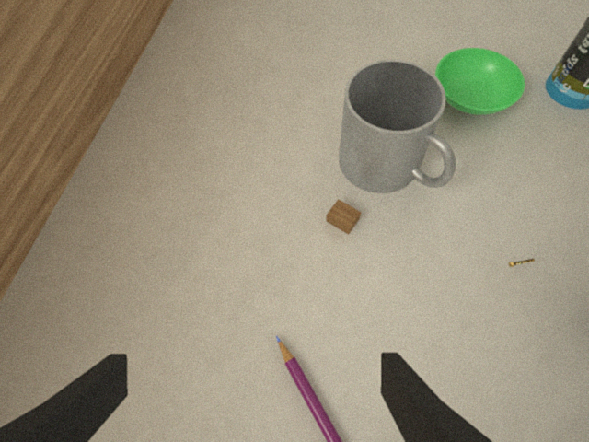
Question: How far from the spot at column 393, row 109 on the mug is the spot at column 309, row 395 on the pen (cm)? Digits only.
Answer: 30

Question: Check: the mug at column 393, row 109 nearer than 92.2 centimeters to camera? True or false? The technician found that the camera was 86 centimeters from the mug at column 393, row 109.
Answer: true

